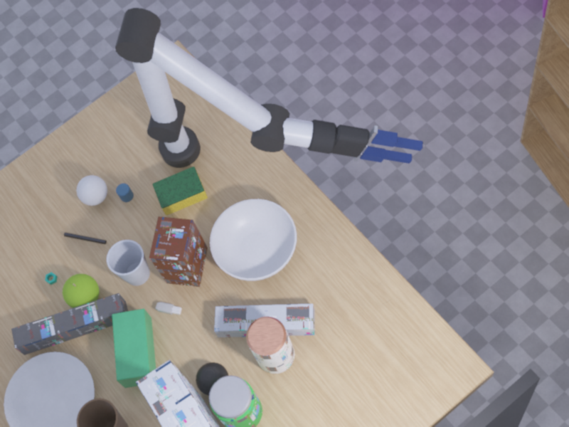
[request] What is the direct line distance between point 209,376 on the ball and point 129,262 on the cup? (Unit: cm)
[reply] Around 28 cm.
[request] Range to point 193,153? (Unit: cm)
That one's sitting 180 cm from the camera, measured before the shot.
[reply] The depth is 180 cm.
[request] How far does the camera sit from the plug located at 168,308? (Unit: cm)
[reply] Depth: 170 cm.
